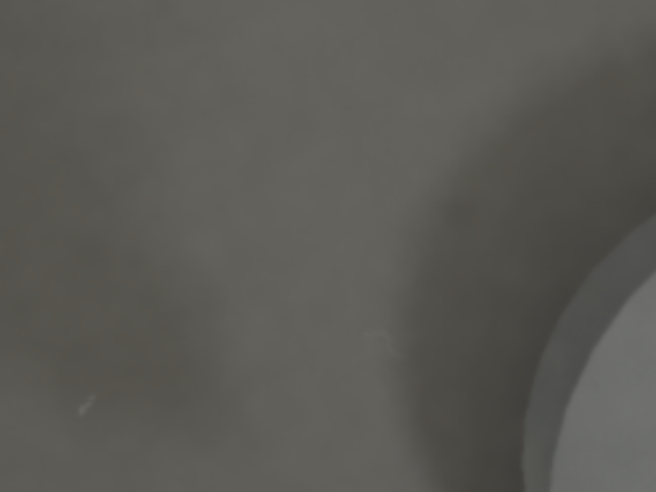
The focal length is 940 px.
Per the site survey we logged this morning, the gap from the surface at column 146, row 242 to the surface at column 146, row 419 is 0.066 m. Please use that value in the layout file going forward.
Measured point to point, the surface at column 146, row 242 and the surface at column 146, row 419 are 0.066 m apart.
